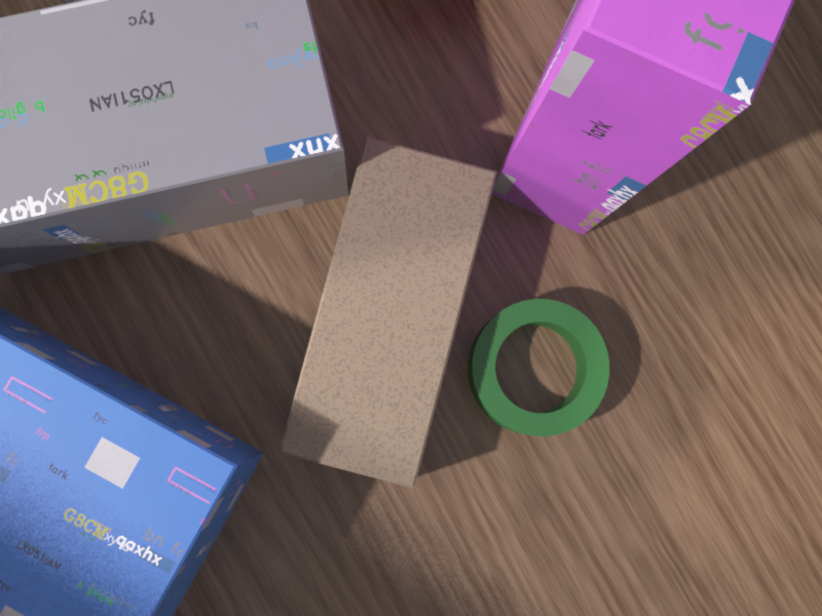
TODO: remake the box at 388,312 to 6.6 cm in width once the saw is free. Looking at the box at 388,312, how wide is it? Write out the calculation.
Distance from the camera: about 35.7 cm
Opposite edges: (323, 294), (455, 329)
Span in pixels = sqrt((455 - 323)^2 + (329 - 294)^2) = 137 px
Focal length: about 1090 px
True span = distance from the camera * span in pixels / focal length = 35.7 * 137 / 1090 = 4.5 cm
